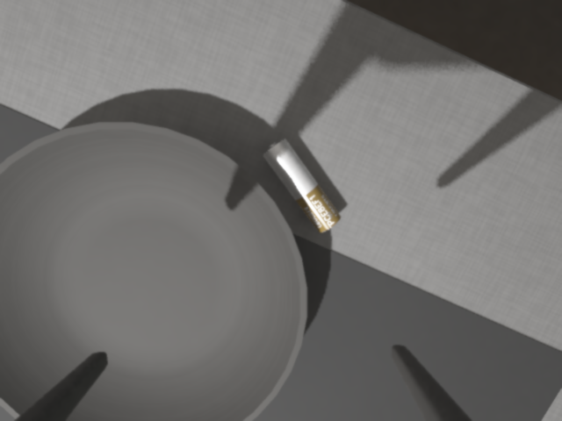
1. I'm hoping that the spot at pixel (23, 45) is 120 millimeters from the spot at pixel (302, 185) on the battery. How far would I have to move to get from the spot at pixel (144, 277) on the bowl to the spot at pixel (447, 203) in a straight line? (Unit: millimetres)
169 millimeters.
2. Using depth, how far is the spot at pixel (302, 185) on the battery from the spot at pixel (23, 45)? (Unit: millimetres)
157 millimeters.
